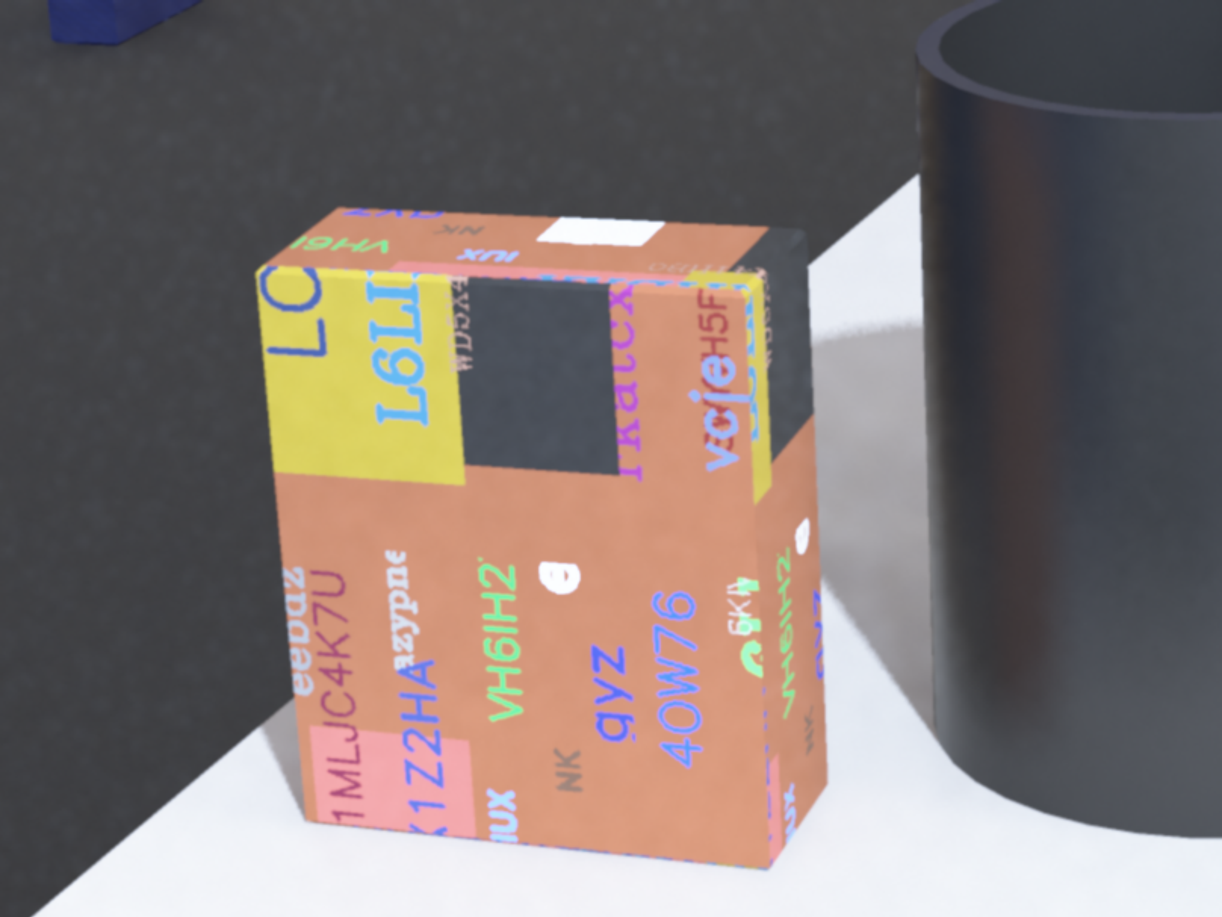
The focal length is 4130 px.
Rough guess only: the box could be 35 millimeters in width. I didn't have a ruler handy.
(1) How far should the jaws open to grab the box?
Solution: about 71 millimeters
